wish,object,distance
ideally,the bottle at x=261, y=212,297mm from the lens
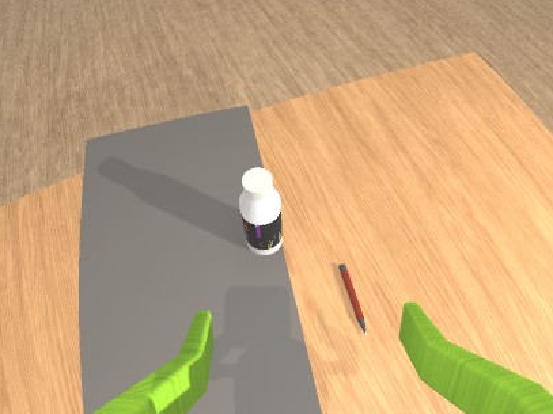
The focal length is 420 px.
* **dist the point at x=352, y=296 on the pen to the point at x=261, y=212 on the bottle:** 145mm
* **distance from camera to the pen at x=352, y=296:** 463mm
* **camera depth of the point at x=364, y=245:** 506mm
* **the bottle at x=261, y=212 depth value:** 424mm
